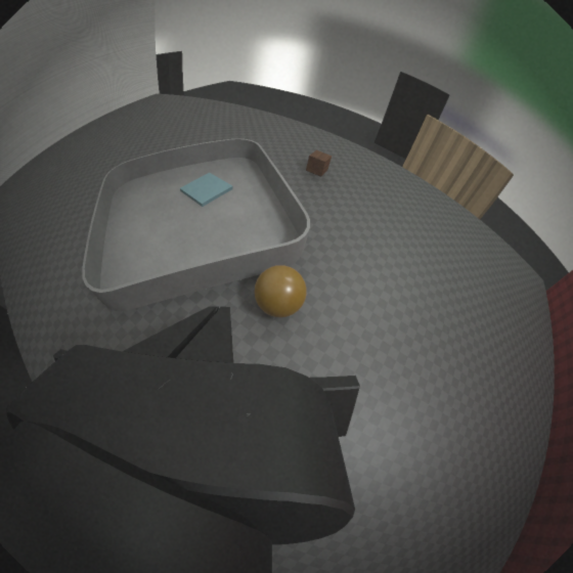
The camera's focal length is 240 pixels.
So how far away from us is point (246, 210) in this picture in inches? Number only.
10.6
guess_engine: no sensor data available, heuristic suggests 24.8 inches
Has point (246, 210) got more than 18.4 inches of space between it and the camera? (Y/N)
N.
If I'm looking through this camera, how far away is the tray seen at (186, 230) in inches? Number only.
9.5
